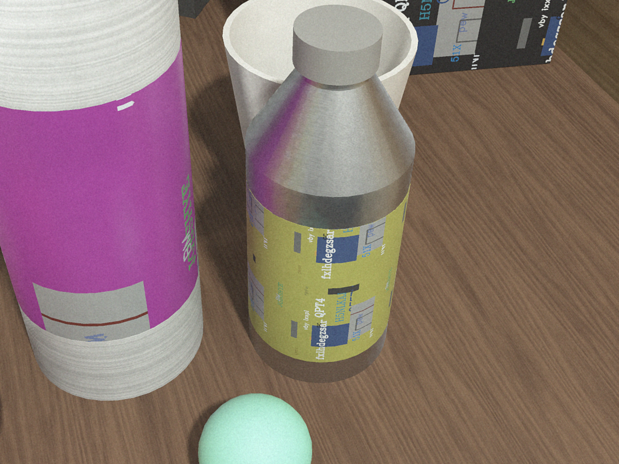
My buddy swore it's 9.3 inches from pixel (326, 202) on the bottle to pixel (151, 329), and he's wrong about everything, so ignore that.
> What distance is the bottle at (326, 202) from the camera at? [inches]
11.5 inches
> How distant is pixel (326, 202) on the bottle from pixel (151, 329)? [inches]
3.7 inches
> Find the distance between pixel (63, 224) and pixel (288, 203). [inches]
3 inches
